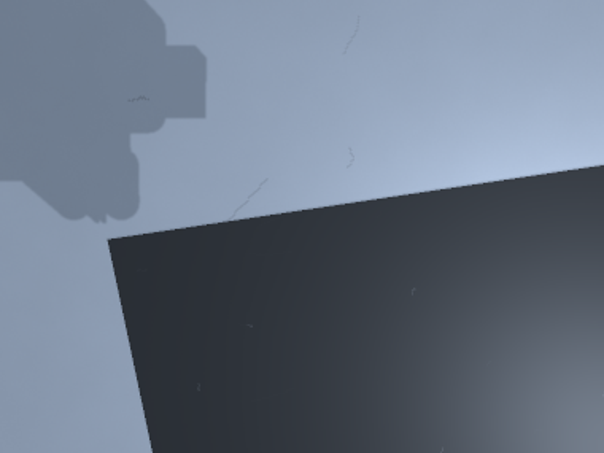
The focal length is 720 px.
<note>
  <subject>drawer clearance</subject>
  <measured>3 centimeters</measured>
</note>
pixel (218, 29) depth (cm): 25
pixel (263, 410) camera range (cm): 27
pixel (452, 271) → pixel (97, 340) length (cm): 13
